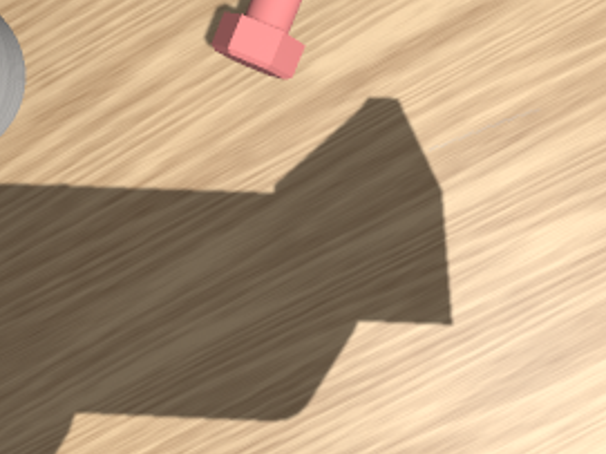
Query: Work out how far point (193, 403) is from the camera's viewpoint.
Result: 0.257 m.
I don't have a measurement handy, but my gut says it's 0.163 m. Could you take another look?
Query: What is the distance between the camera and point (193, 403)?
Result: 0.257 m.
